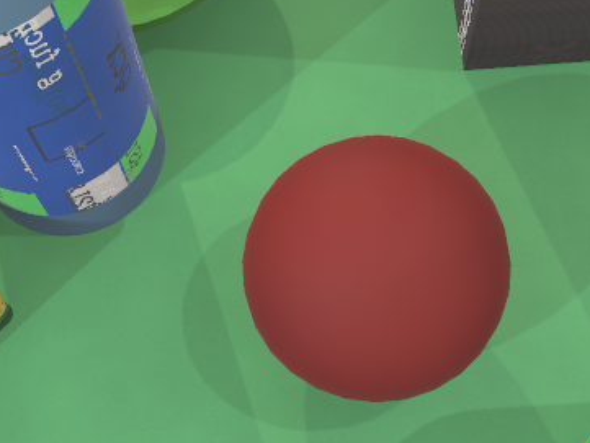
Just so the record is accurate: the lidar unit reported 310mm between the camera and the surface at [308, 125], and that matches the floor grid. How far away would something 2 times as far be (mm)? 620mm
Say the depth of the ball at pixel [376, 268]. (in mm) 222mm
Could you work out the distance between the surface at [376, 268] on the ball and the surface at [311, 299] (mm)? 17mm
